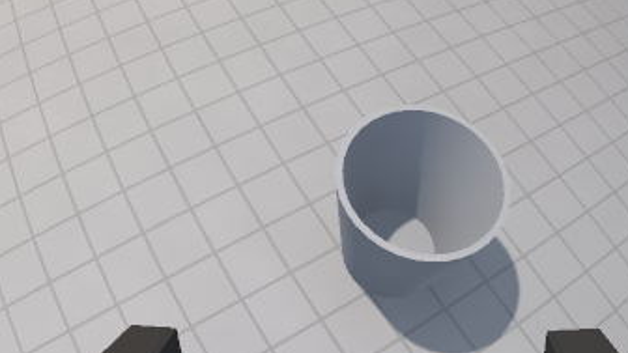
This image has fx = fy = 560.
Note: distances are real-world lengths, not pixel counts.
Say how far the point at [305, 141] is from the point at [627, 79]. 25.2 centimetres
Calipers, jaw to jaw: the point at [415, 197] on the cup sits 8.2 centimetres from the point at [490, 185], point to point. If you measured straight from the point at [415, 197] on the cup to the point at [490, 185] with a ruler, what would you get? 8.2 centimetres
